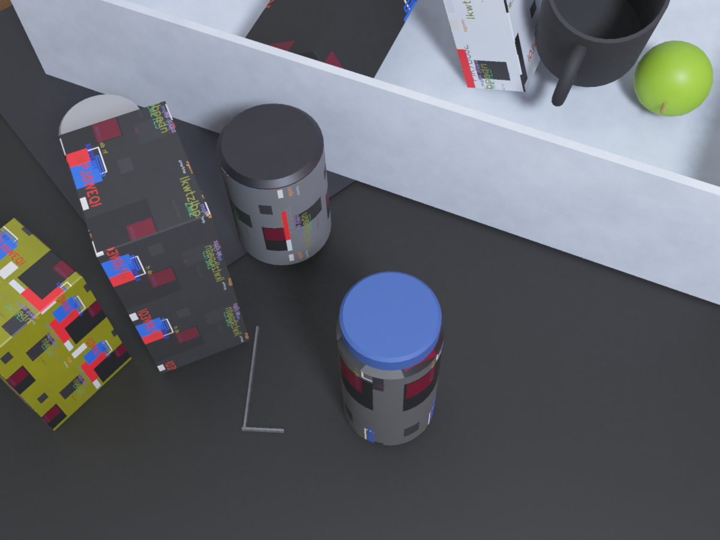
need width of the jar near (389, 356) 6 centimetres.
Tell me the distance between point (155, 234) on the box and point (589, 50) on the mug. 34.9 centimetres.
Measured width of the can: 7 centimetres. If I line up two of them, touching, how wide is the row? 14 centimetres.
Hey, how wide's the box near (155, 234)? 6.7 centimetres.
